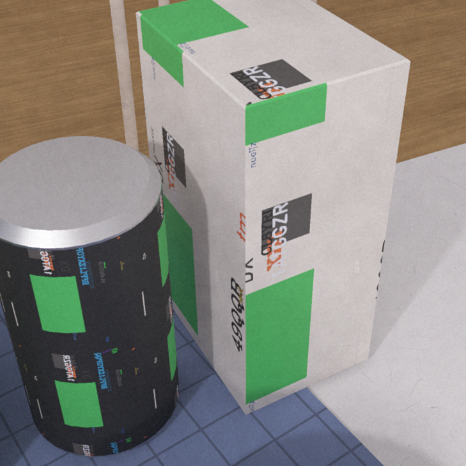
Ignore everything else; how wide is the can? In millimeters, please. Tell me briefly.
Approximately 63 mm.
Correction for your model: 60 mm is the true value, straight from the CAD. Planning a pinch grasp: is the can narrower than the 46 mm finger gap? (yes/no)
no
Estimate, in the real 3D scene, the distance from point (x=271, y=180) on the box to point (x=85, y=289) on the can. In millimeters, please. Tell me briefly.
71 mm
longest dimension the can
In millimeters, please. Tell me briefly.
126 mm end to end.
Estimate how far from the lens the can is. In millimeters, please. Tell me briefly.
The depth is 247 mm.
